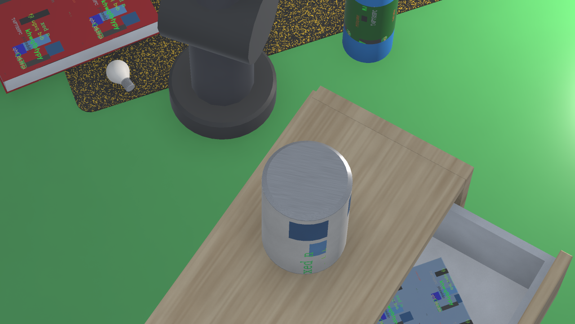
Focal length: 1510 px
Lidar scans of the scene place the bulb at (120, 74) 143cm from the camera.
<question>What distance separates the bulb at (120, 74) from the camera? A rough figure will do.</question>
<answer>143cm</answer>
